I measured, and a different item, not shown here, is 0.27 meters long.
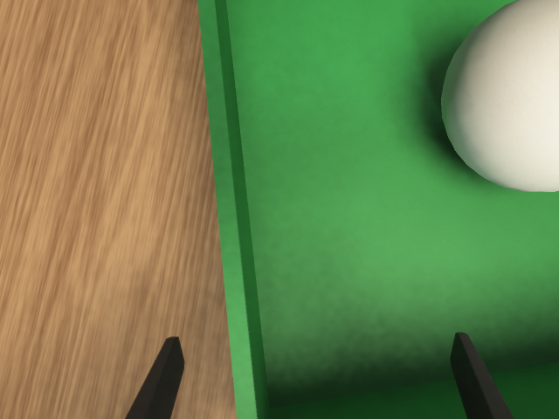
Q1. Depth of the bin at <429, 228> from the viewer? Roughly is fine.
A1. About 0.17 meters.

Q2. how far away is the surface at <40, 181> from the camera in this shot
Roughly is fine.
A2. About 0.18 meters.

